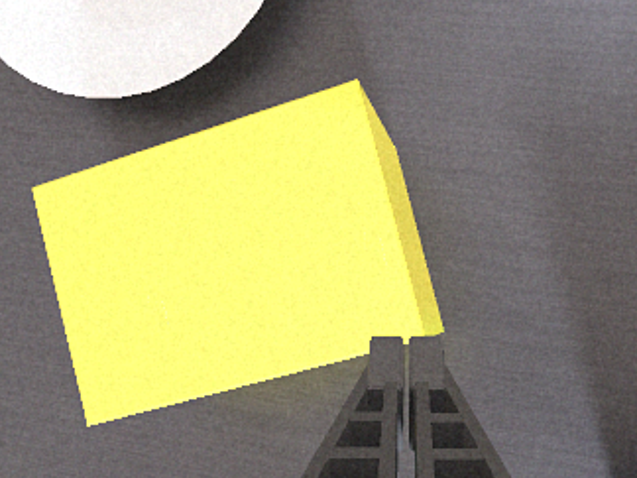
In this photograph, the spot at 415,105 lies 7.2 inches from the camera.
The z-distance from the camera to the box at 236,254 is 5.2 inches.
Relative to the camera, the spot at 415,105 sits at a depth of 7.2 inches.
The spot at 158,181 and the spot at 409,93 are 3.2 inches apart.
